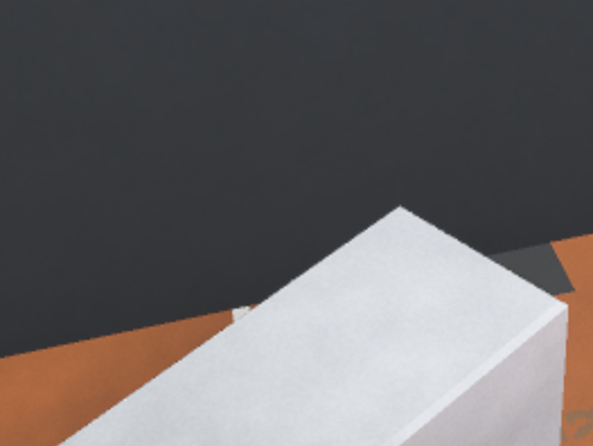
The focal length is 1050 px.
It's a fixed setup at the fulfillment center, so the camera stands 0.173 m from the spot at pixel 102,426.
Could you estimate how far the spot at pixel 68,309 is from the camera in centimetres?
63.5 cm.

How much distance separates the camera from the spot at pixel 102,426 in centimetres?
17.3 cm.

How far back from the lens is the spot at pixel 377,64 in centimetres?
56.1 cm.

